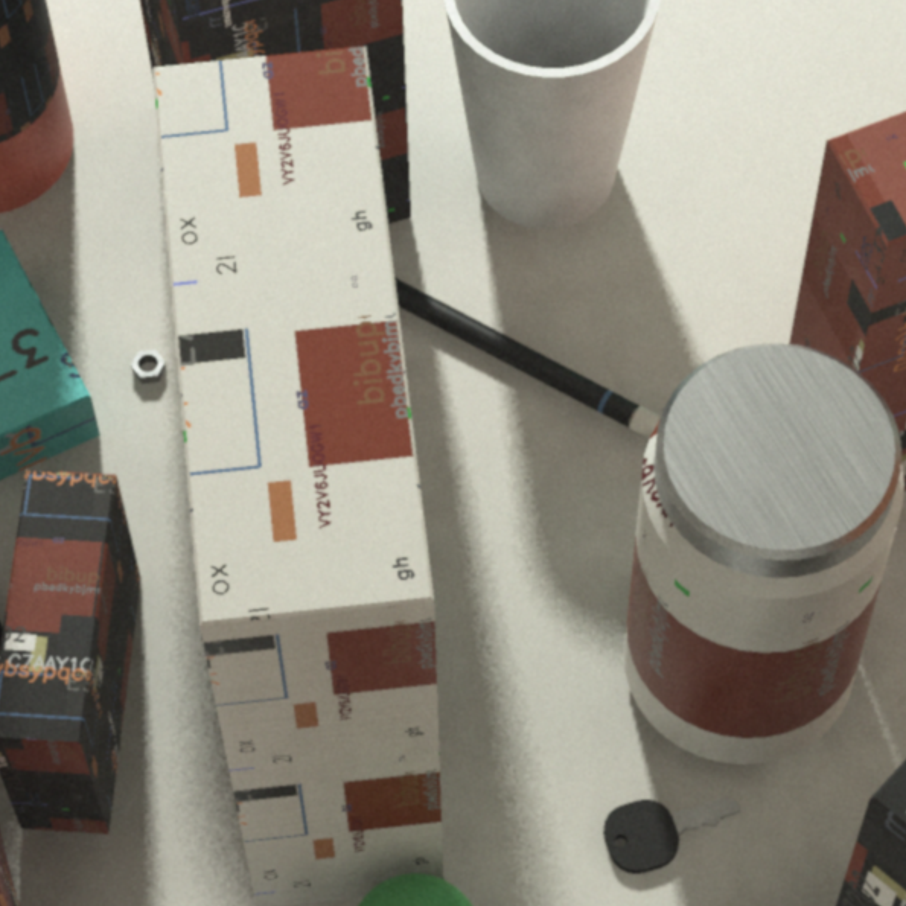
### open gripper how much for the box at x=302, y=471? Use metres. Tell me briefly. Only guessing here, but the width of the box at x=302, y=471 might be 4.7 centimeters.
About 0.056 m across.

